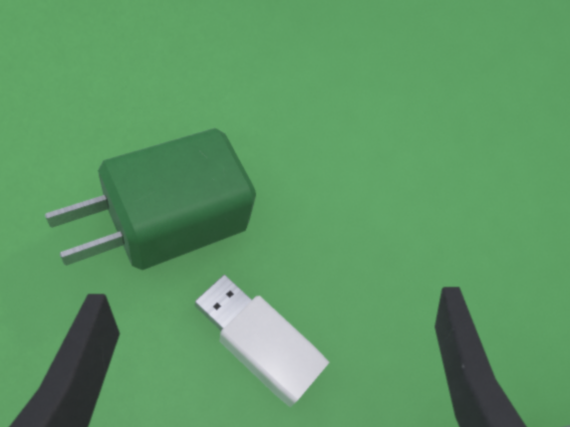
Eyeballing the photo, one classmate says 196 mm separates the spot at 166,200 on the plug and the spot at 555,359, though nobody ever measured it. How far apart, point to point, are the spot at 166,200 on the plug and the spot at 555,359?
Just about 138 mm.
